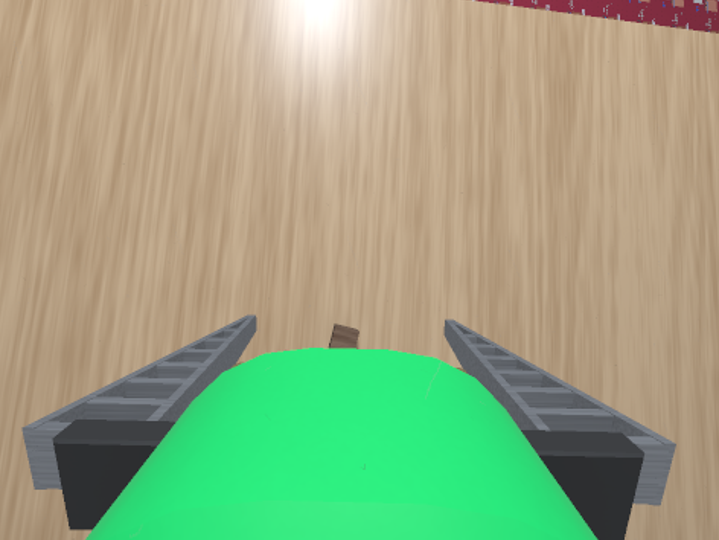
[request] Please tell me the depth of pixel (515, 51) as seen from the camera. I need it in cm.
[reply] Approximately 34.8 cm.
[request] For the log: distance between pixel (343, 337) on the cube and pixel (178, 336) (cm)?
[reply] approx 14.1 cm
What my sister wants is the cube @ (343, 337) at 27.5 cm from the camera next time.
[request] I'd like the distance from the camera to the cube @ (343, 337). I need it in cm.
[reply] Approximately 28.1 cm.
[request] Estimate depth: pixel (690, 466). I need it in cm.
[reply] 32.8 cm or so.
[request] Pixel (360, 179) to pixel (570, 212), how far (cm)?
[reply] Close to 21 cm.
